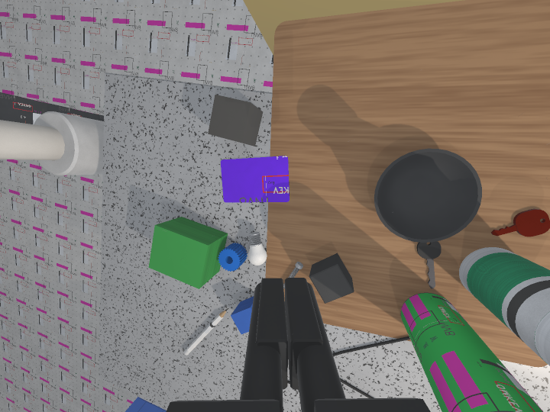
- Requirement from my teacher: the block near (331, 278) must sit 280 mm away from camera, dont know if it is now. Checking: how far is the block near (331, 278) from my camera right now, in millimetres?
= 237
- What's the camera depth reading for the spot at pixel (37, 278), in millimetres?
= 1545
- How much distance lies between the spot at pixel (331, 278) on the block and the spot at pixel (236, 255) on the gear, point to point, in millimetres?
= 114
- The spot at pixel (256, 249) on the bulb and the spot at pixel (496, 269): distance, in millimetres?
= 225
